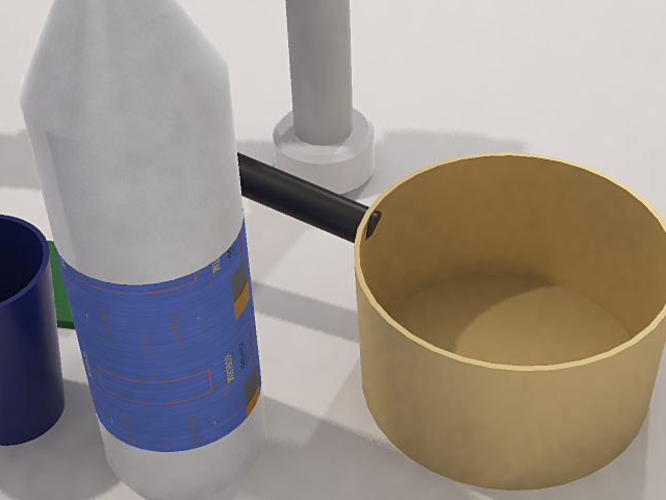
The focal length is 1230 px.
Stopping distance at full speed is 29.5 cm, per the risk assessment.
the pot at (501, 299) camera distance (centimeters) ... 74.1
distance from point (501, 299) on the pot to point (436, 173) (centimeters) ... 9.6
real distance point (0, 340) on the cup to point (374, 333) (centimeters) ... 18.6
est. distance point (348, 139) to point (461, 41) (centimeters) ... 19.8
